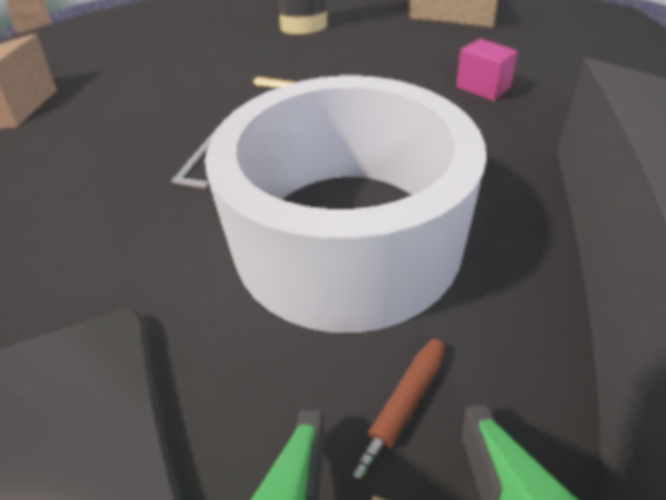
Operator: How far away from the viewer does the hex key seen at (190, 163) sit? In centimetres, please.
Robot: 21.5 cm
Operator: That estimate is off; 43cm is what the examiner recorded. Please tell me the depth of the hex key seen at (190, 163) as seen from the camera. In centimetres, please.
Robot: 43 cm
